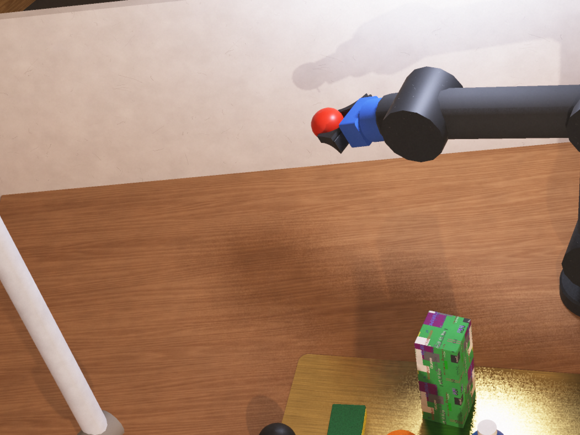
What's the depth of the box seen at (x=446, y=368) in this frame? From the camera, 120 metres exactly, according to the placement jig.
It looks closer to 2.09 metres, so I'd double-check that 120 metres.
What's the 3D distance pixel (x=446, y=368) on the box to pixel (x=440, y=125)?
Roughly 0.39 metres.
